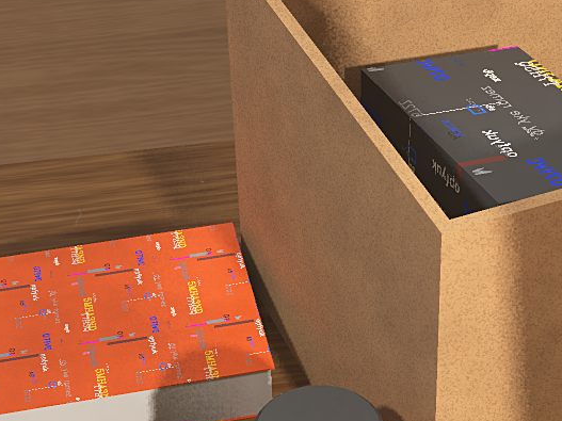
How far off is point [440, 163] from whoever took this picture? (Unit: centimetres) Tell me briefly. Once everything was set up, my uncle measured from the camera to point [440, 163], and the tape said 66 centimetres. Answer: The scene depth at point [440, 163] is 66 centimetres.
